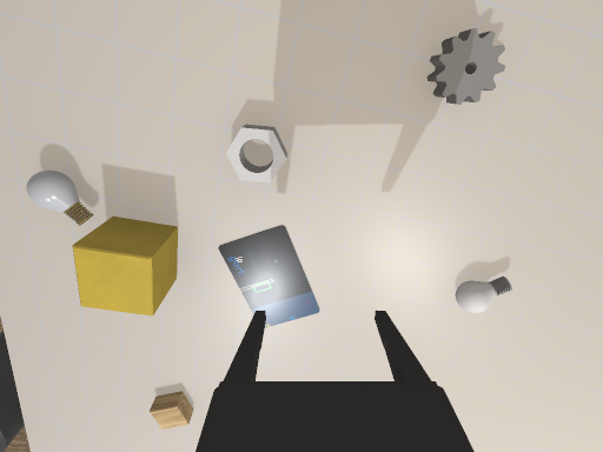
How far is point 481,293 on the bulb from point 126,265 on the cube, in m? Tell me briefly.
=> It's about 0.243 metres.
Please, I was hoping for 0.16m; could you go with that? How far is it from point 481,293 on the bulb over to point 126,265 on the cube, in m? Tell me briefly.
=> They're about 0.243 metres apart.
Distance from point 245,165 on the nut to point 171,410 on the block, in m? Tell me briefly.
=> The distance is about 0.242 metres.
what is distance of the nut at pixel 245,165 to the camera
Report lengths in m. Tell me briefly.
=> 0.195 metres.
